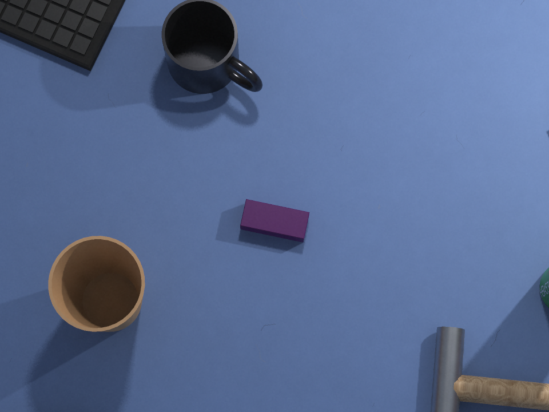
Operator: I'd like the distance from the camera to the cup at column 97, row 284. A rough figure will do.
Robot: ~129 centimeters
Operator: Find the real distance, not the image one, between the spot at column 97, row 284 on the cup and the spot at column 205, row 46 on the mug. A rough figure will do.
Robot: ~26 centimeters
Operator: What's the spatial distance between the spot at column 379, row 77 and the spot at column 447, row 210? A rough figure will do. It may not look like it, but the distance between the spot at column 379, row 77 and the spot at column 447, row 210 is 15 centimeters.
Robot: 15 centimeters
